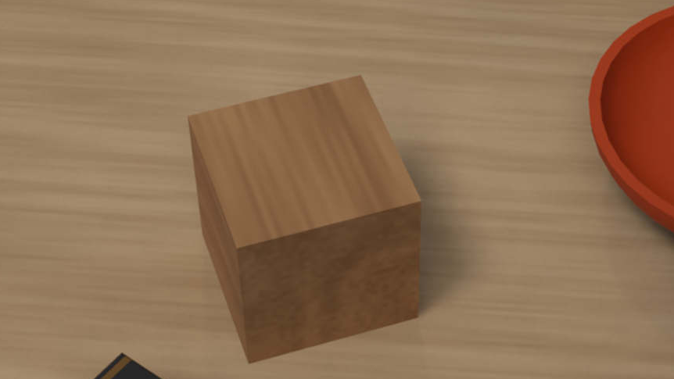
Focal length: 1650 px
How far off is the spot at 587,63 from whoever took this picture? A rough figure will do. The camera is 18 in from the spot at 587,63.
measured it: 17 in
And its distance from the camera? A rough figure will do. Depth: 17 in.
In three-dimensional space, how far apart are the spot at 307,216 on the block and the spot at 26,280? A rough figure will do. 3 in
